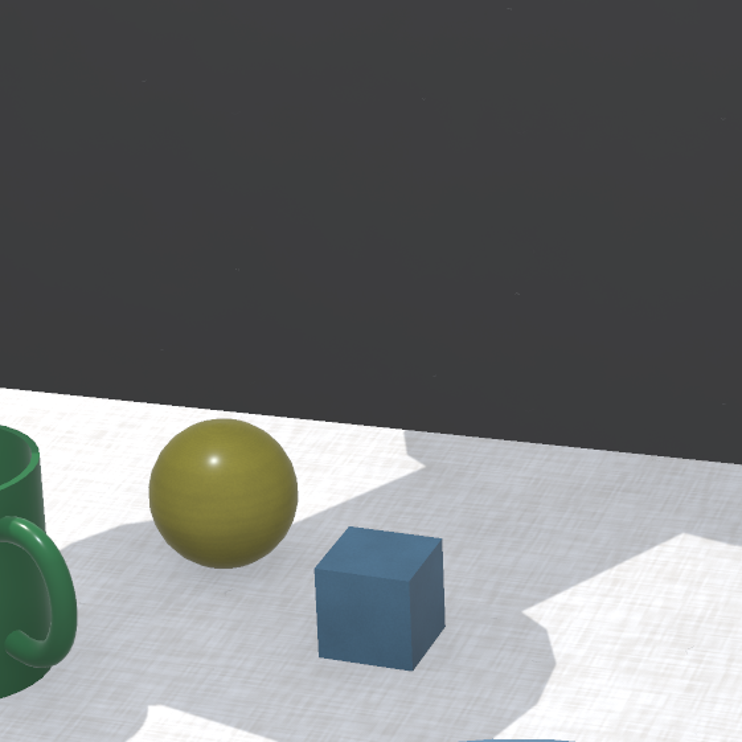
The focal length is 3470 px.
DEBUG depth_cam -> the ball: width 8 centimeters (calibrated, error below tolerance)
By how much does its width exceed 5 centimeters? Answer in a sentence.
That would be 3 centimeters.
